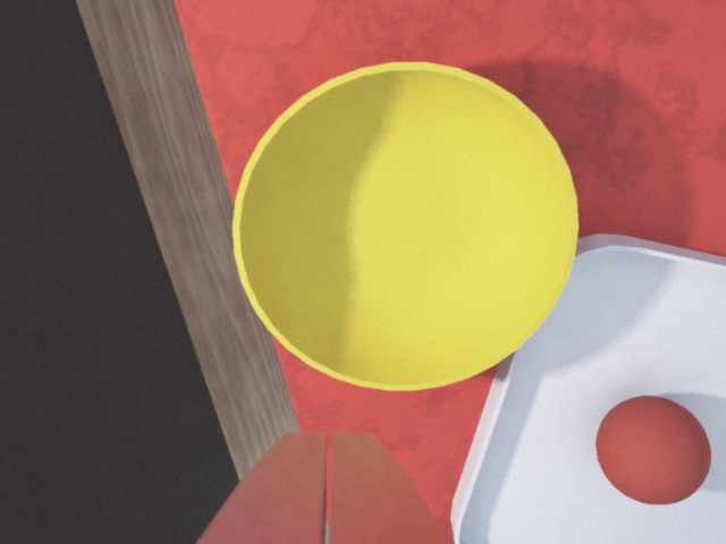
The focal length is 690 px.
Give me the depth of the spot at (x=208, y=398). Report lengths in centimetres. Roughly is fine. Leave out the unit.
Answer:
122
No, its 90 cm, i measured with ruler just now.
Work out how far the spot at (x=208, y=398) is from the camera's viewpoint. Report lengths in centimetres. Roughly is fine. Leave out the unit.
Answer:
90
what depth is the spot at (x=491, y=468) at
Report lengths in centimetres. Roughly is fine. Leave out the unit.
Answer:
30
